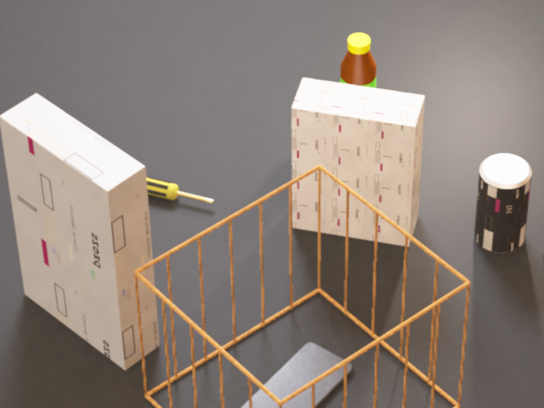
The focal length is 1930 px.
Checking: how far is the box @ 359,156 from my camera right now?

About 2.44m

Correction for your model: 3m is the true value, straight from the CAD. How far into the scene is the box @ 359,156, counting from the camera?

3m

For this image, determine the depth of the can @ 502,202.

About 3.01m

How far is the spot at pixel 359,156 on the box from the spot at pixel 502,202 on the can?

About 0.23m

